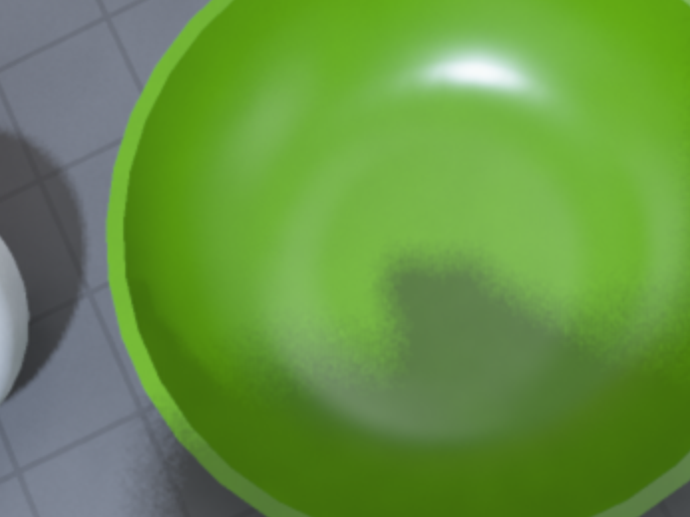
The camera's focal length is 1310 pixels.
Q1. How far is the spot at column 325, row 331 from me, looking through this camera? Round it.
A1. 10 inches.

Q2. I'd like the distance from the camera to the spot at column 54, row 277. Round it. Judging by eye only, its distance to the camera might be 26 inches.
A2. 10 inches.

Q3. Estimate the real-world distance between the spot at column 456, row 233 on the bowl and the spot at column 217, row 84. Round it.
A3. 2 inches.

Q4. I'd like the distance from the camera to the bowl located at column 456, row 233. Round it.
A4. 10 inches.

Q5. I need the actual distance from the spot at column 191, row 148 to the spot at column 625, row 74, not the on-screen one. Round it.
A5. 3 inches.

